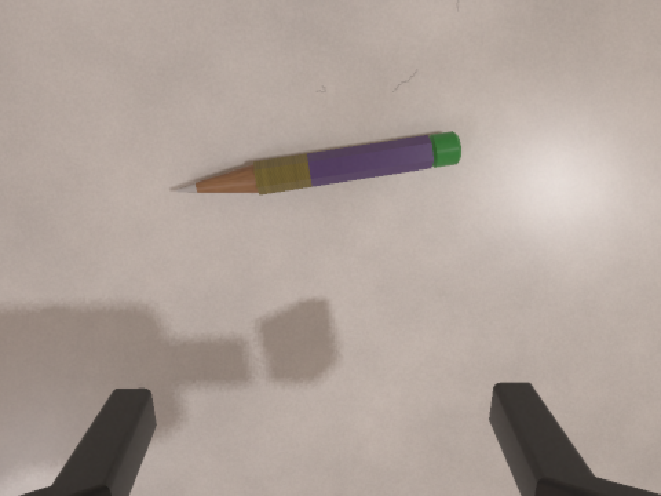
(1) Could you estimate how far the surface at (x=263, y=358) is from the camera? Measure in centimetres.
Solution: 18.6 centimetres or so.
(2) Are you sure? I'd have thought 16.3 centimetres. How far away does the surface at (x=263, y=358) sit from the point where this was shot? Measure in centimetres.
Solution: 18.6 centimetres or so.
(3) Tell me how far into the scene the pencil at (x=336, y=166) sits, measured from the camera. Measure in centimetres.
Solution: Maybe 16.8 centimetres.
